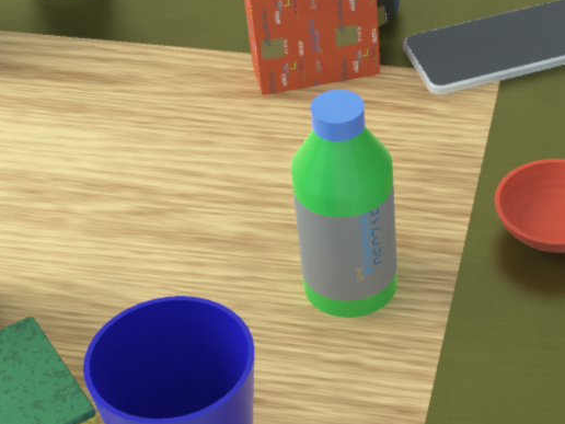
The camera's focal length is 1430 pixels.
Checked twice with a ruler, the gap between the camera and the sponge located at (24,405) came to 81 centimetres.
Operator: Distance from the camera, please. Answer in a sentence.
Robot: The camera sees the sponge located at (24,405) at a depth of 81 centimetres.
